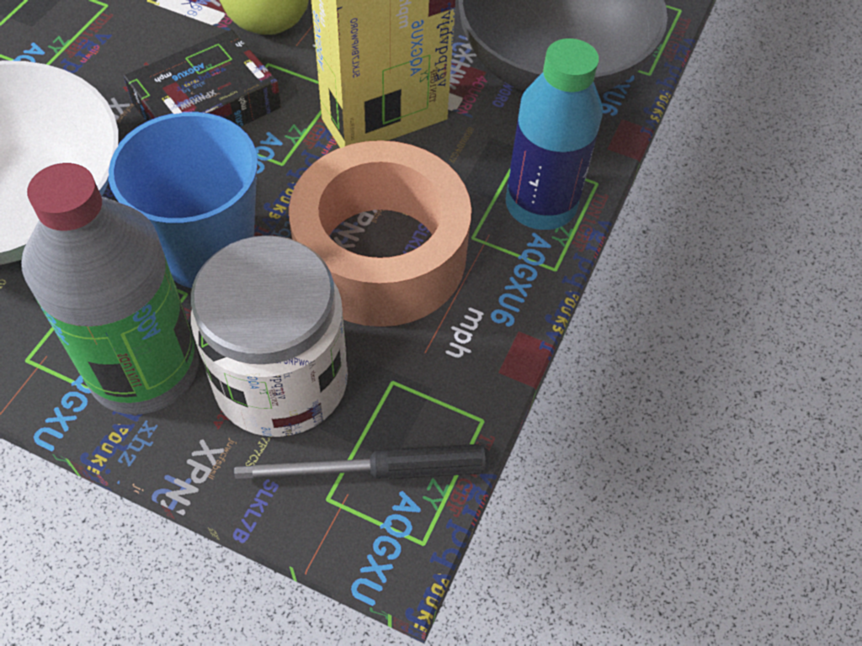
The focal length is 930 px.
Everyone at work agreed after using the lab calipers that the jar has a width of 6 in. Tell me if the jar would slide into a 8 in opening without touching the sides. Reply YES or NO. YES
